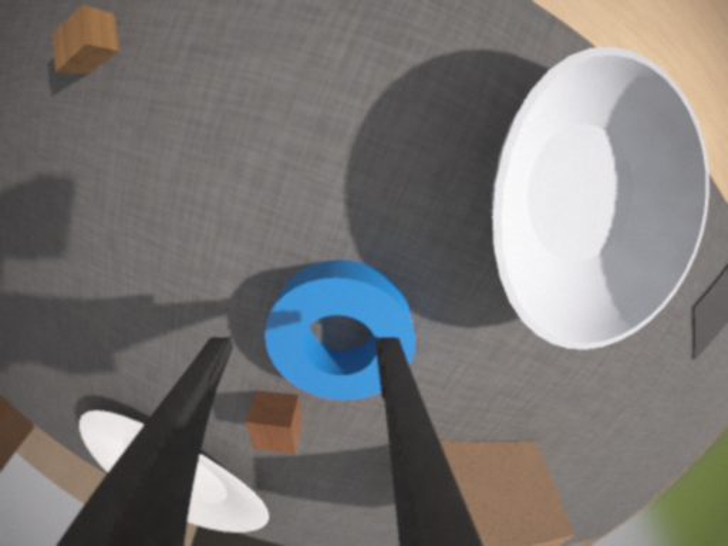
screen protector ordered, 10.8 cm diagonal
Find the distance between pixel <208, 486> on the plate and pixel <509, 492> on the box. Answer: About 24.5 cm.
